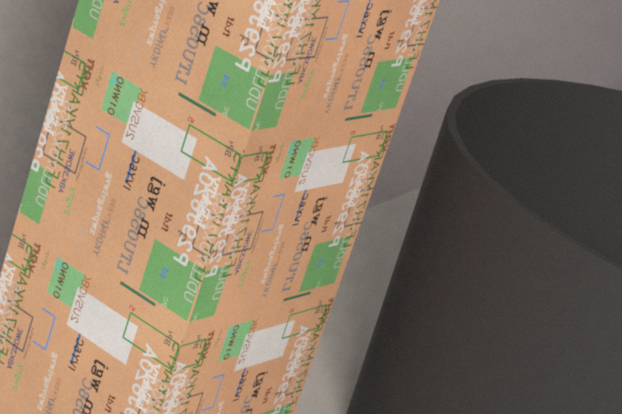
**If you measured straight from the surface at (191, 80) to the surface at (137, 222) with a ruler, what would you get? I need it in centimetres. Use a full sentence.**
Measured in 3D, the distance from the surface at (191, 80) to the surface at (137, 222) is 4.5 centimeters.

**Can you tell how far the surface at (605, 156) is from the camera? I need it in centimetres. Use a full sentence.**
The range from the camera to the surface at (605, 156) is 75.8 centimeters.

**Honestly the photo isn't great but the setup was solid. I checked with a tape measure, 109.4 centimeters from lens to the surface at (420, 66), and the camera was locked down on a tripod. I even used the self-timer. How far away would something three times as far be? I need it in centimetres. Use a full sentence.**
That comes to 328.2 centimeters.

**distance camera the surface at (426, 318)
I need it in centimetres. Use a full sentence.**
Along the camera's viewing axis, the surface at (426, 318) is 64 centimeters out.

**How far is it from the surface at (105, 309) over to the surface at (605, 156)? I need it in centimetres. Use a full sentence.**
As the crow flies, the surface at (105, 309) to the surface at (605, 156) is 24.2 centimeters.

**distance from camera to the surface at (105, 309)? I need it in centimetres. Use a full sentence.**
Relative to the camera, the surface at (105, 309) sits at a depth of 58.9 centimeters.

